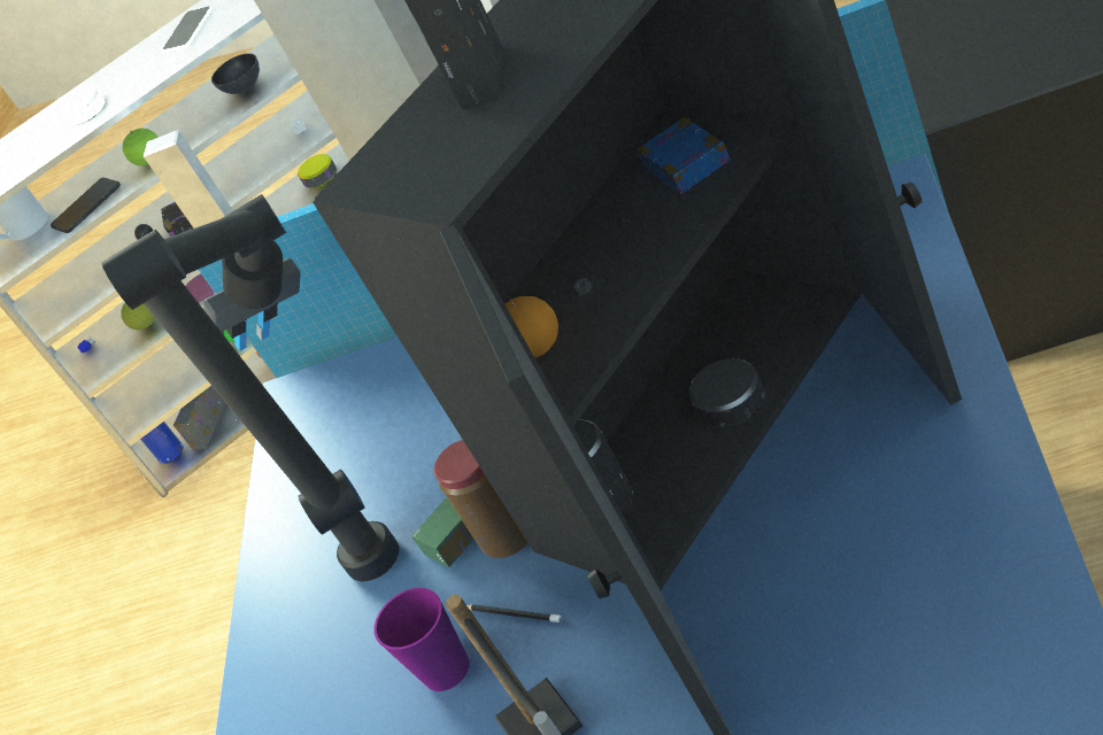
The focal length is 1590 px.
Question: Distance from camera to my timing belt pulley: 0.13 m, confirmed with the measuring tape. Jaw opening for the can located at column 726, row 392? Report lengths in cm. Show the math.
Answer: Distance ≈ 185.3 cm
Edge pixels: (695, 408), (758, 377)
Span in the image = √((758 − 695)² + (408 − 377)²) = 70 px
Real span = distance × span in the image / focal length = 185.3 × 70 / 1590 = 8.2 cm
